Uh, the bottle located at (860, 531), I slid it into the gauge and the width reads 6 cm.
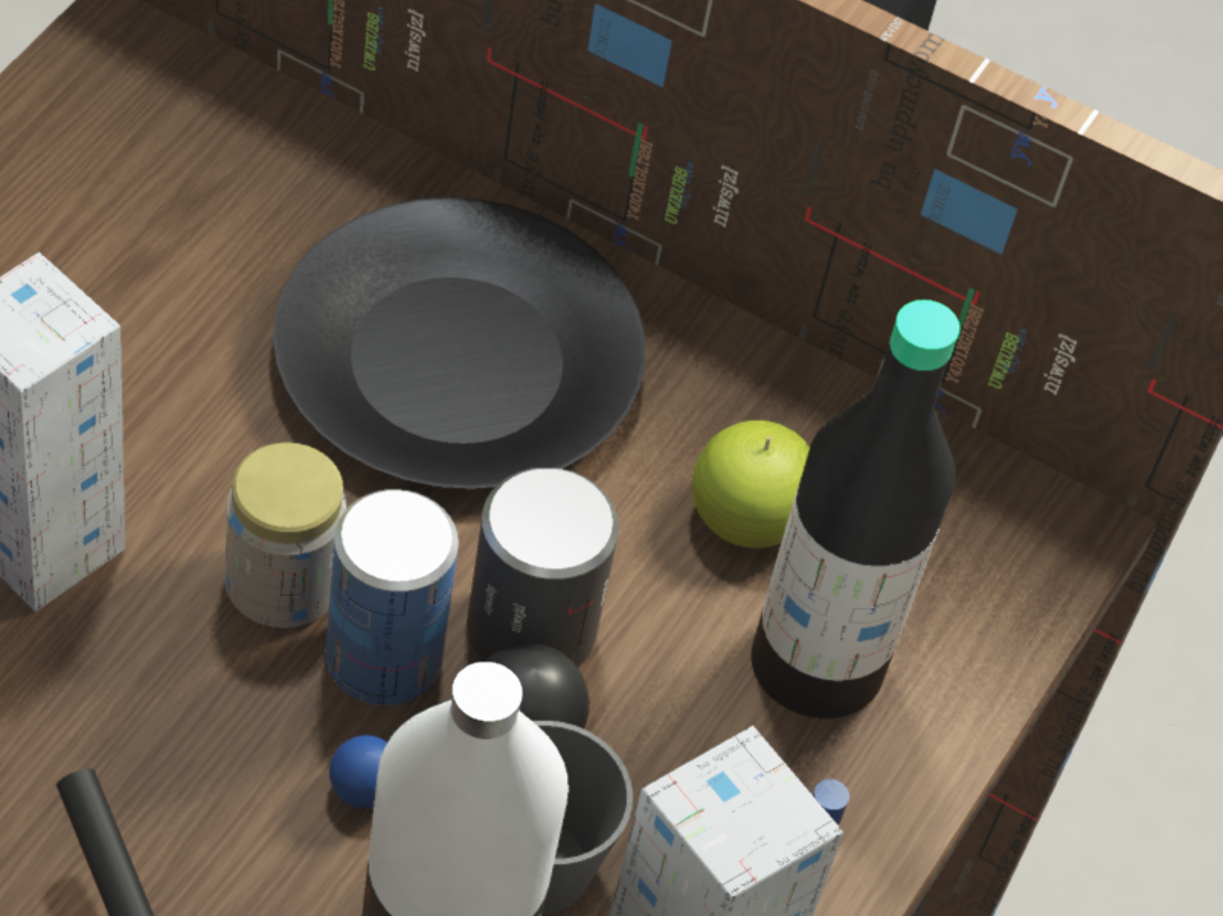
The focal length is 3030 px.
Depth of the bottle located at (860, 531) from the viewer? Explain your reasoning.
True span = 6.0 cm (given)
Edges: (800, 485), (937, 531)
Apparent span = √((937 − 800)² + (531 − 485)²) = 145 px
Depth = focal length × true span ÷ apparent span = 3030 × 6.0 ÷ 145 = 125.4 cm
